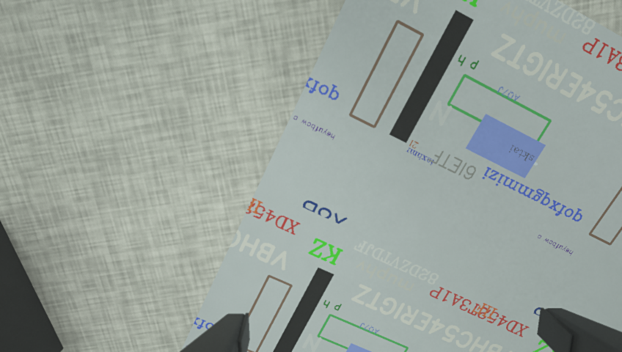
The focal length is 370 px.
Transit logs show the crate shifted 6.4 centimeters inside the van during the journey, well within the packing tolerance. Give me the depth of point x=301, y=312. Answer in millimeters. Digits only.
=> 190
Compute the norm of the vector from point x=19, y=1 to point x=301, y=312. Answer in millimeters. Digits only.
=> 188
